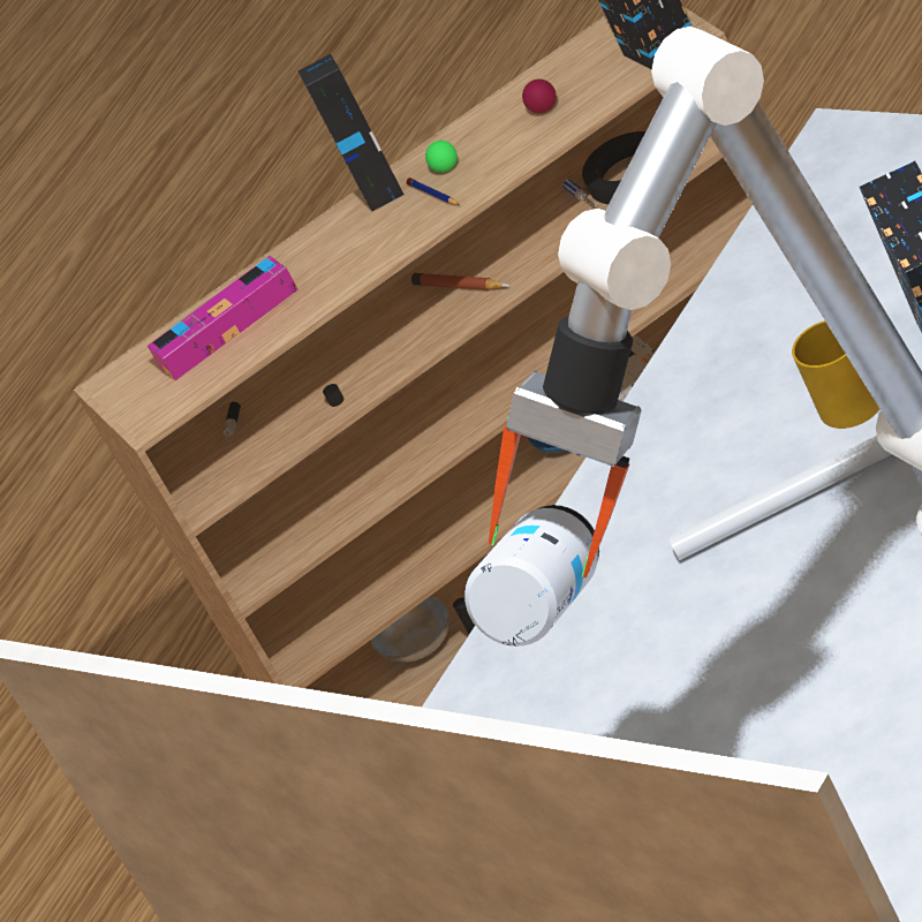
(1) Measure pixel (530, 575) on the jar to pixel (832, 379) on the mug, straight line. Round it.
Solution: 65 cm
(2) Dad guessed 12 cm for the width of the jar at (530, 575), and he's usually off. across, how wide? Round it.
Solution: 8 cm
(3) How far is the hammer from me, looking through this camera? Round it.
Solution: 434 cm
